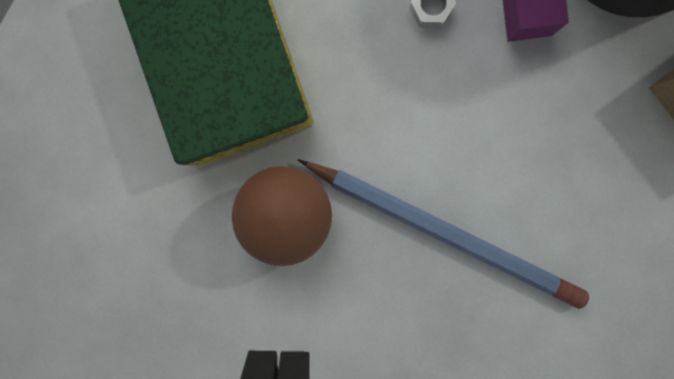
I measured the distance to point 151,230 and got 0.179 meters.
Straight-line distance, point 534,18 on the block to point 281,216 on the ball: 0.096 meters.
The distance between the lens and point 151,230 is 0.179 meters.
